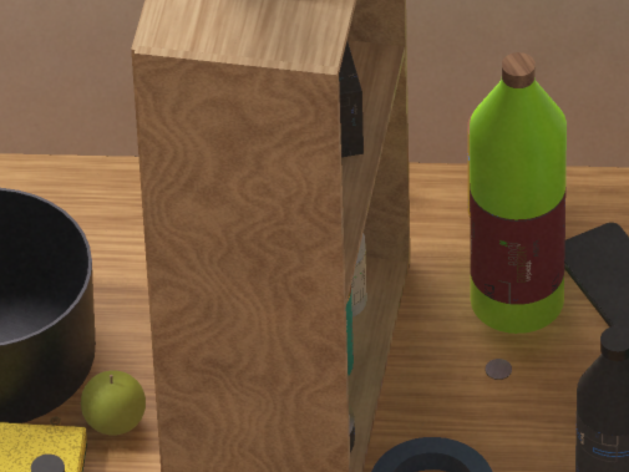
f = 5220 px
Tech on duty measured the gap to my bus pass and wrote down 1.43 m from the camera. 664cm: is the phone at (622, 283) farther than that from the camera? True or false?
False
